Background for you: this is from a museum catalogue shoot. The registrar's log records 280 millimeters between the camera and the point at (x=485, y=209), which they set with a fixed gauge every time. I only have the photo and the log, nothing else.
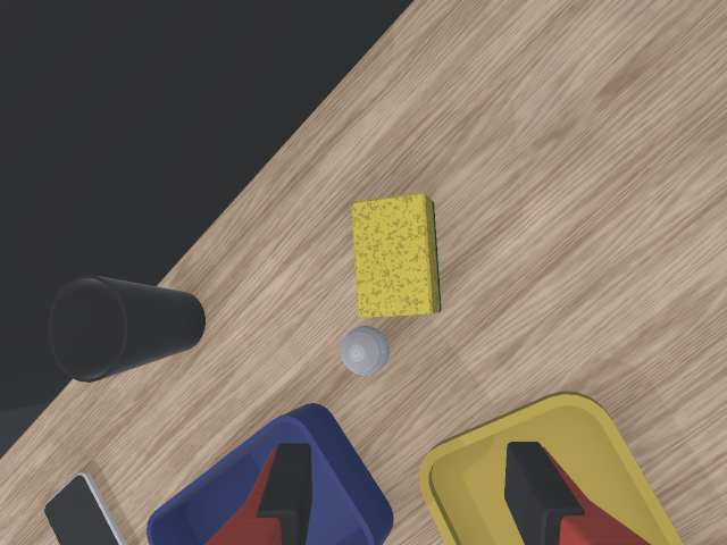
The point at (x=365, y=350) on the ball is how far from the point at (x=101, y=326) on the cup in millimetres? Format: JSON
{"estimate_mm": 176}
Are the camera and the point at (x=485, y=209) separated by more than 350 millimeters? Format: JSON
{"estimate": false}
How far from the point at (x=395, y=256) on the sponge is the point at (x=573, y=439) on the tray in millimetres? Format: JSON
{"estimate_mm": 134}
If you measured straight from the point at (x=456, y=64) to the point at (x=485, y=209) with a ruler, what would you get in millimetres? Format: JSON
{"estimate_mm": 89}
